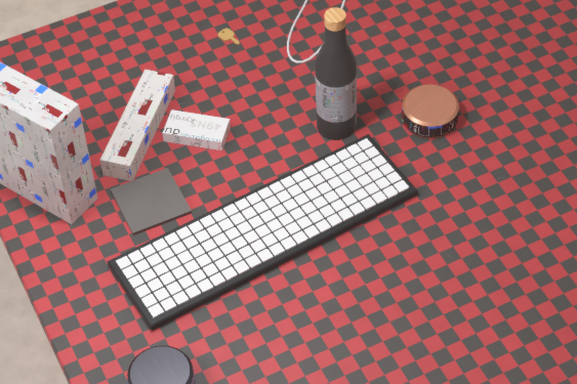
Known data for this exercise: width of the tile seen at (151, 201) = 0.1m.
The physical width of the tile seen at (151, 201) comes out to 0.1m.
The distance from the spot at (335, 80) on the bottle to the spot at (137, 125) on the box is 0.3m.
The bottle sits 2.4m from the camera.
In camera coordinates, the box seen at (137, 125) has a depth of 2.4m.
